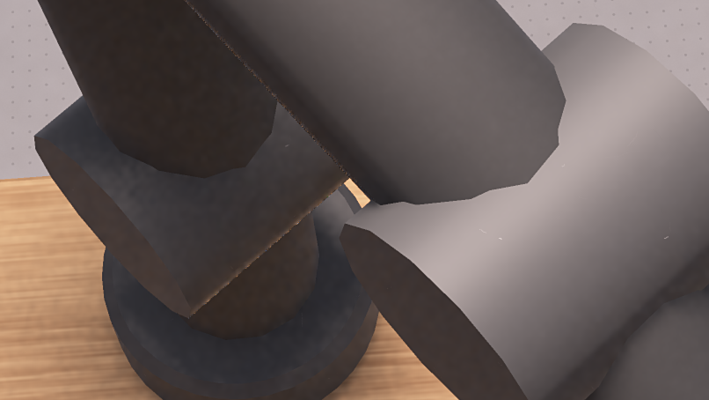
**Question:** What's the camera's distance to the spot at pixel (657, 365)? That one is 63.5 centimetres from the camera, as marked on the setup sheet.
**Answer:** 63.5 centimetres

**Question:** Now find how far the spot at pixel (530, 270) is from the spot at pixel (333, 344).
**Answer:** 28.5 centimetres

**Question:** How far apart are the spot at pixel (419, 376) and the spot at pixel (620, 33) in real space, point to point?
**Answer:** 95.8 centimetres

